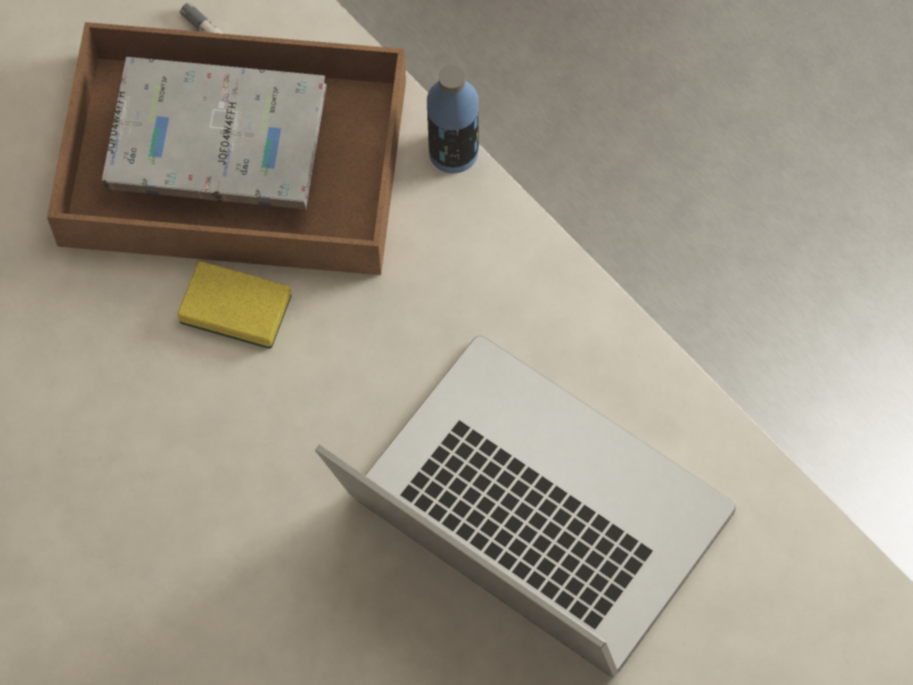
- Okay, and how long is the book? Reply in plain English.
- 0.24 m.
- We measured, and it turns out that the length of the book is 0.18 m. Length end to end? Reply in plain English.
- 0.18 m end to end.
